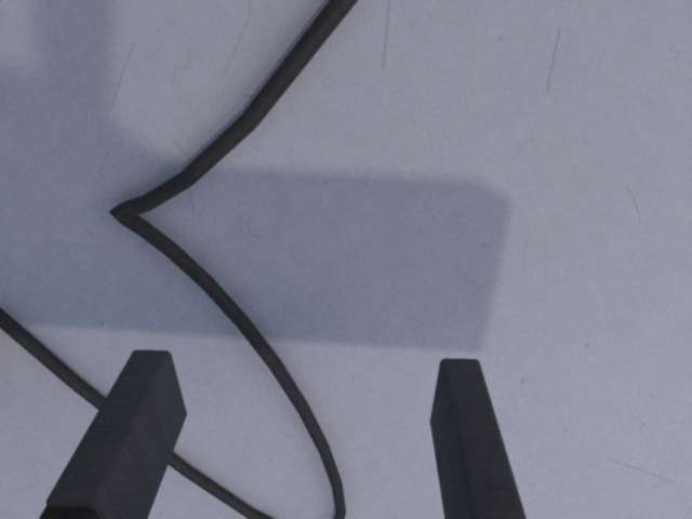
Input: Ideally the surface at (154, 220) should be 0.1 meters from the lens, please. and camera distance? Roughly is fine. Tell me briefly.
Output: The depth at the surface at (154, 220) is 0.12 meters.
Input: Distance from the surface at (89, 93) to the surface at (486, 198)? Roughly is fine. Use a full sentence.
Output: Measured in 3D, the distance from the surface at (486, 198) to the surface at (89, 93) is 0.1 meters.
